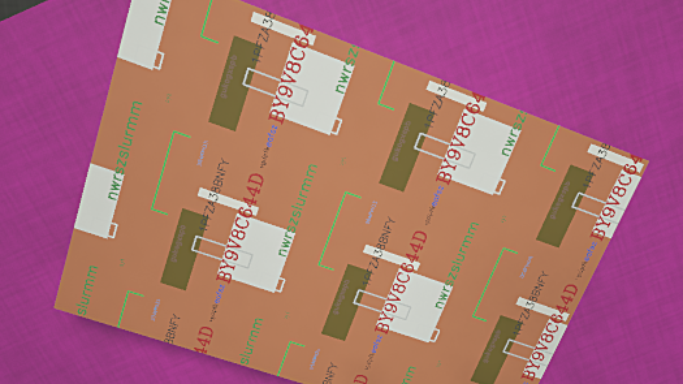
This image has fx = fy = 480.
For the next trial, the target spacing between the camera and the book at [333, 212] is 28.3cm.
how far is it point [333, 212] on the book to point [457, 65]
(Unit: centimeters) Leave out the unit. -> 8.4
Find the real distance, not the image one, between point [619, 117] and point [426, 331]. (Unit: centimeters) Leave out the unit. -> 13.2
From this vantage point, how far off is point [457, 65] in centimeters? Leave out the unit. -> 20.9
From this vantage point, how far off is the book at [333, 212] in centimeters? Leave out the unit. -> 20.8
